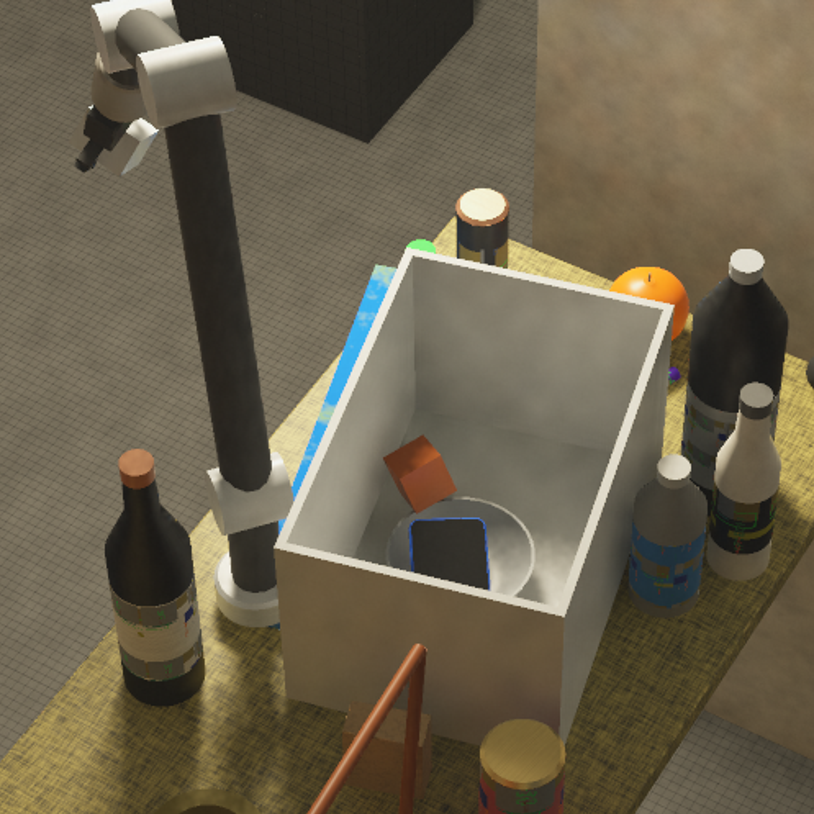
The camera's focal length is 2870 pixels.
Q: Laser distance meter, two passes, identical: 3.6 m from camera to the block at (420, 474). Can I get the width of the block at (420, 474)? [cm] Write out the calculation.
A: Depth = 360.0 cm (as stated)
Edge pixels: (397, 487), (442, 461)
Size in pixels = √((442 − 397)² + (487 − 461)²) = 52 px
Actual size = depth × size in pixels / focal length = 360.0 × 52 / 2870 = 6.5 cm
